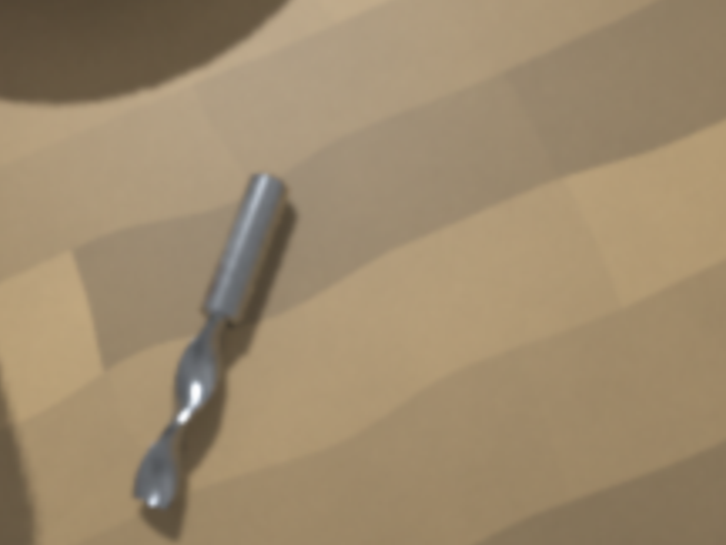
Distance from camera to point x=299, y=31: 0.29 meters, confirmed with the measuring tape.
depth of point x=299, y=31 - 0.29 meters
